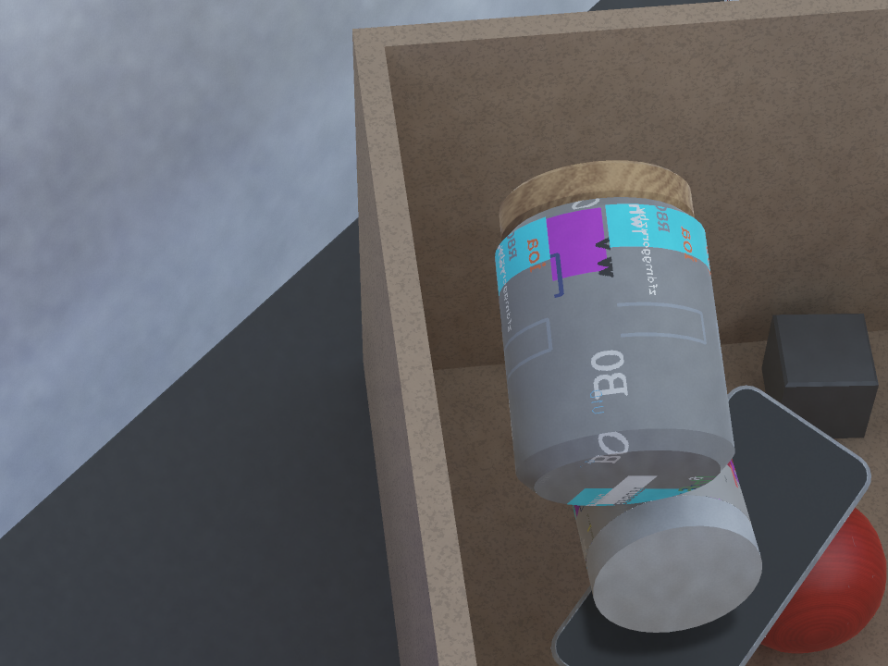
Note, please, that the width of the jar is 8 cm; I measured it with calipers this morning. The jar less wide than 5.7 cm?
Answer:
No.
